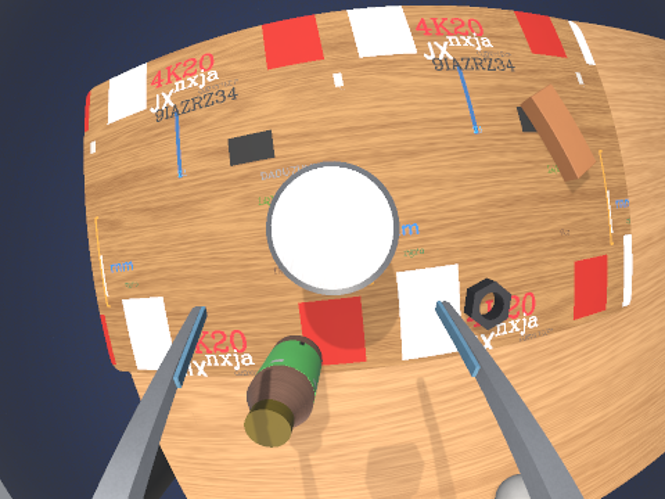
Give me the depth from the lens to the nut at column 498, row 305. 266 mm, roughly.
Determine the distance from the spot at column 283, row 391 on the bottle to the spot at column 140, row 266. The distance is about 210 mm.
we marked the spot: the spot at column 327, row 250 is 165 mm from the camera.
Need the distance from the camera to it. 165 mm.
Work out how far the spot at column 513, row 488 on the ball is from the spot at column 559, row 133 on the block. 372 mm
